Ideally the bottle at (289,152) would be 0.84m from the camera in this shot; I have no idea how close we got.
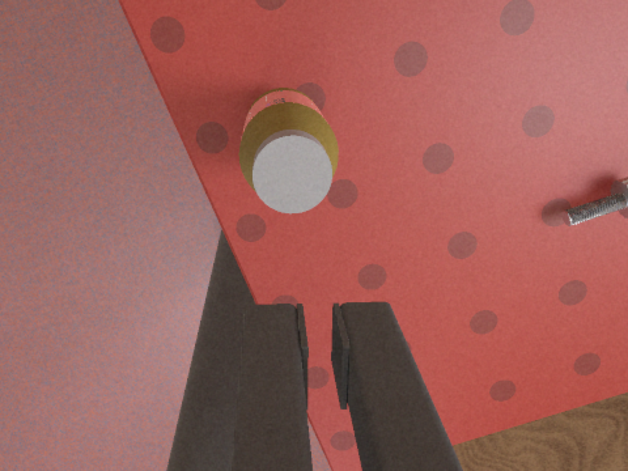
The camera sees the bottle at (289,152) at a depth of 0.193m.
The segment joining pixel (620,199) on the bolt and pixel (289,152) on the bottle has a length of 0.22m.
